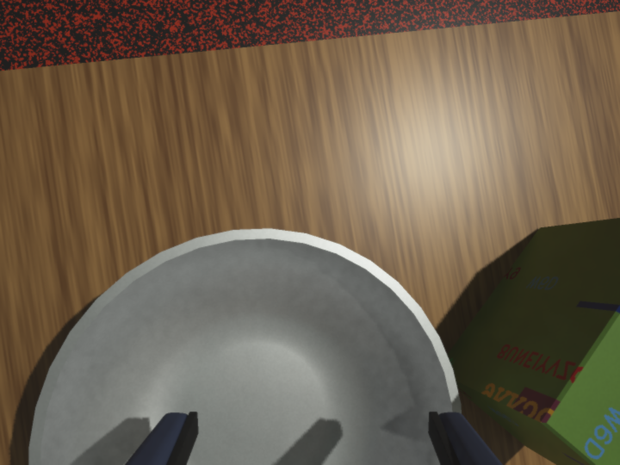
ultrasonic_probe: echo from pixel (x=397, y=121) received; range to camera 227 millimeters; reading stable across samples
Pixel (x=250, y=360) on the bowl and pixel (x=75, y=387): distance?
roughly 65 millimeters

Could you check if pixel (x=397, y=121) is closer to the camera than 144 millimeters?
no

